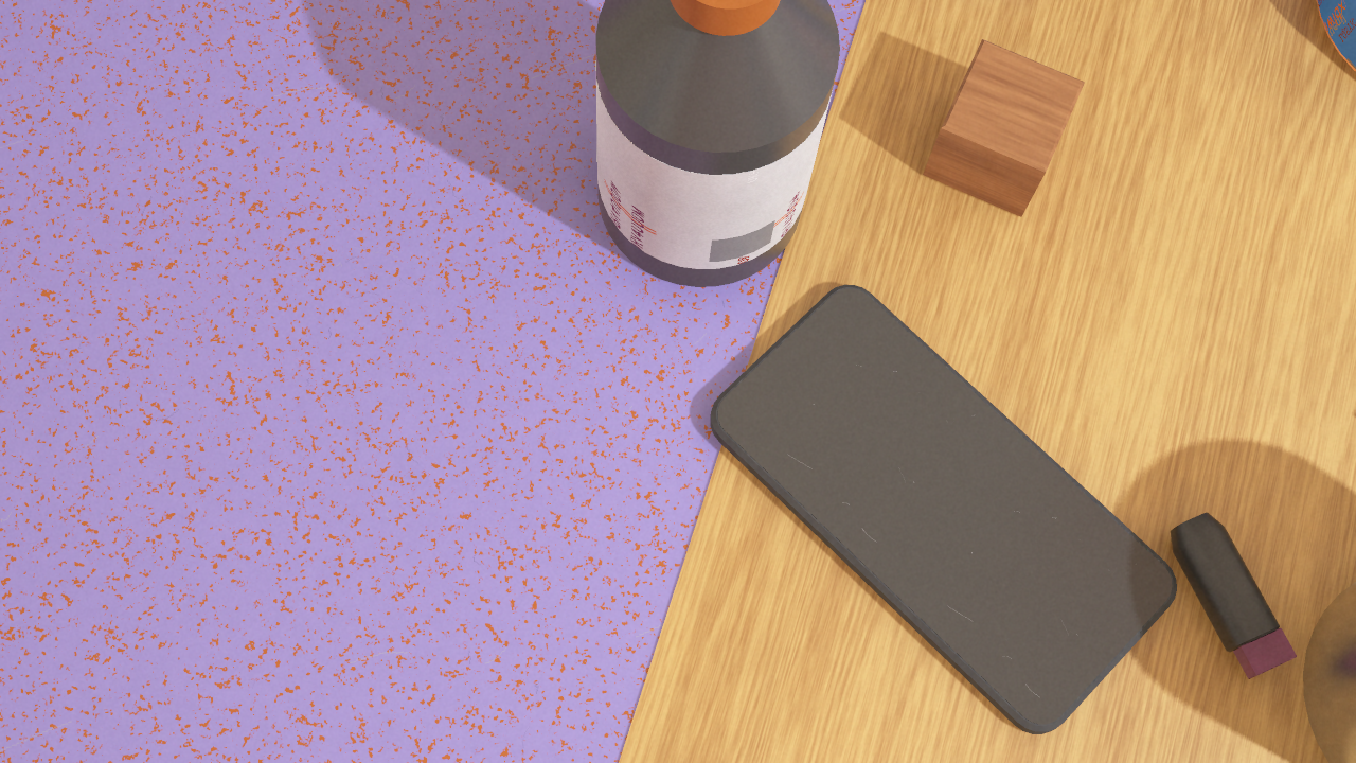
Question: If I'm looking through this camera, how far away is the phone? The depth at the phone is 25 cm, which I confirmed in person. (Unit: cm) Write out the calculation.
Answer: Distance ≈ 25.0 cm, as given
There's nothing to calculate: the depth is 25.0 cm.
